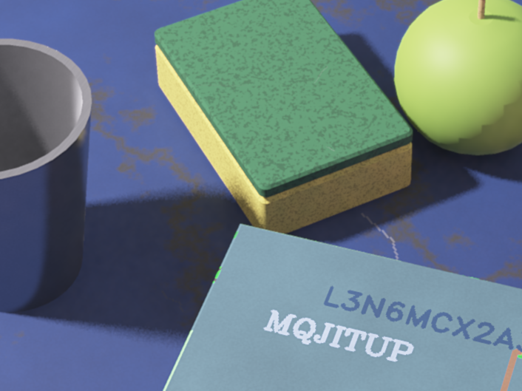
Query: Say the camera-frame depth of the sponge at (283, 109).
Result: 674 mm or so.
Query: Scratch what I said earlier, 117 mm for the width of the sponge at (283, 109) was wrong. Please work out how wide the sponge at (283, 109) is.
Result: Probably around 65 mm.
